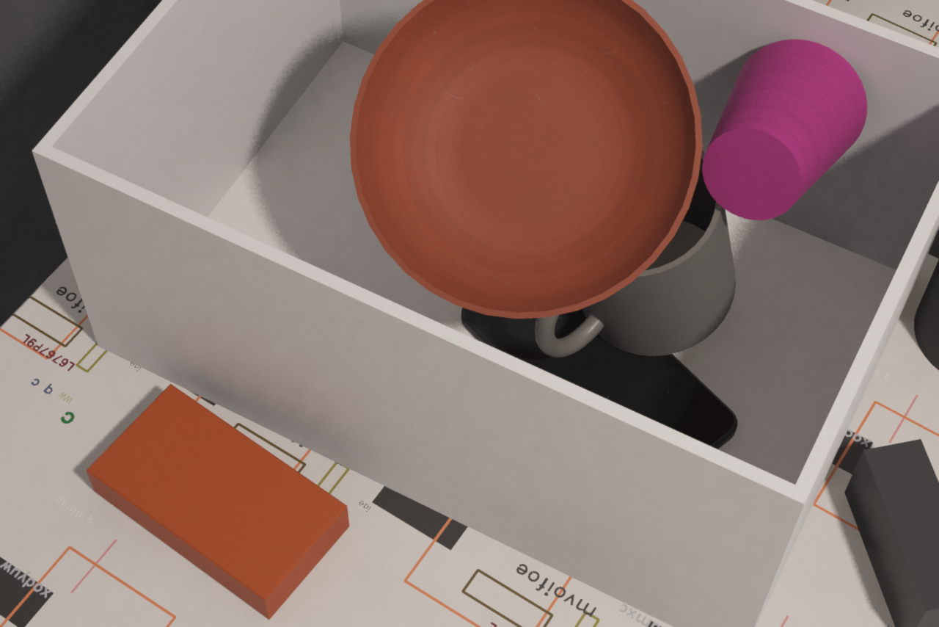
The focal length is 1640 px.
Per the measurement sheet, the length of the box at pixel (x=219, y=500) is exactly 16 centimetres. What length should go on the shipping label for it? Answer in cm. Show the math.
Physical size = 16.0 cm (as stated)
Answer: 16.0 cm
